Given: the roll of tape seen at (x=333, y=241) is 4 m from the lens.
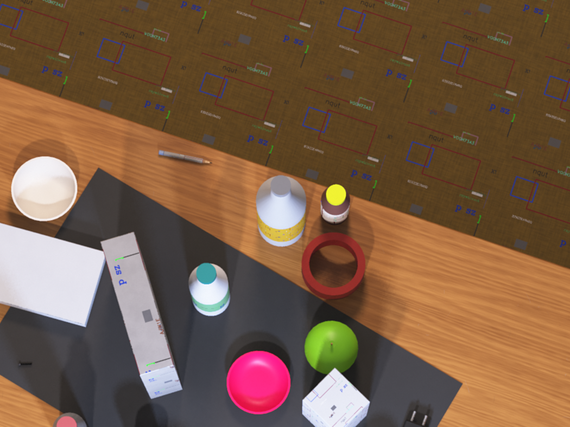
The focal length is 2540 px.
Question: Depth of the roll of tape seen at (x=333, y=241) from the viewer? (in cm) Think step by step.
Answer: Depth = 400.0 cm (from the question)
There's nothing to calculate: the depth is 400.0 cm.
